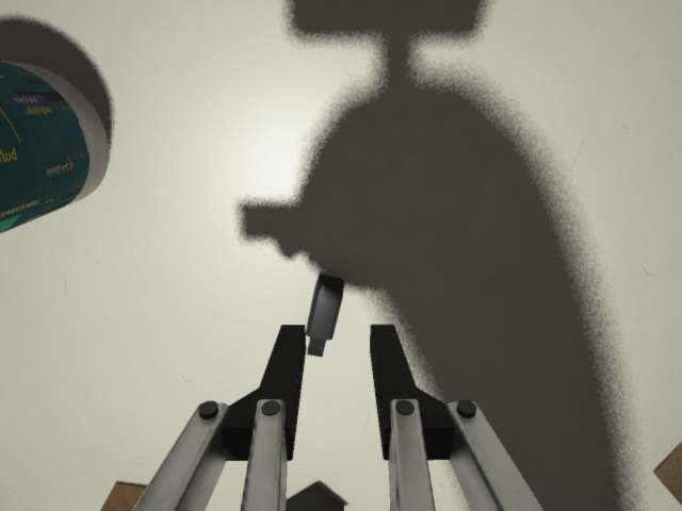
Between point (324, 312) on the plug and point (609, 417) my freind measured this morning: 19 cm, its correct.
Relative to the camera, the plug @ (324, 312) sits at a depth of 18.7 cm.
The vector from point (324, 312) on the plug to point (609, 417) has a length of 19 cm.
